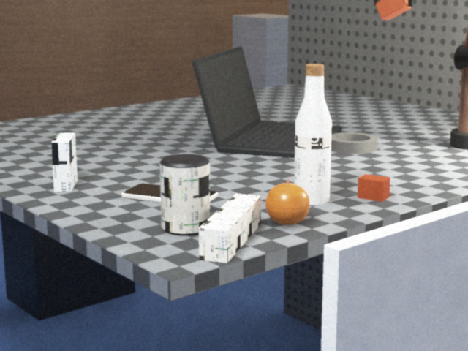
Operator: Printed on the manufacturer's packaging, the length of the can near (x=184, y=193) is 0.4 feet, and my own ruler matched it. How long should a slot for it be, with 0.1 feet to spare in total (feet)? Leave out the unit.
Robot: 0.5
